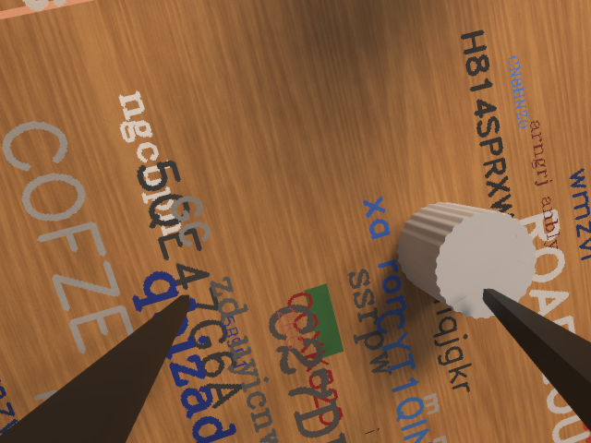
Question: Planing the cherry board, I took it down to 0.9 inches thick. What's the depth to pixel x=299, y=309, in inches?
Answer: 6.4

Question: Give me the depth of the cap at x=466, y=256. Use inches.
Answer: 5.4

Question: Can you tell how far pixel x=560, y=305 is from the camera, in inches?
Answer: 7.1

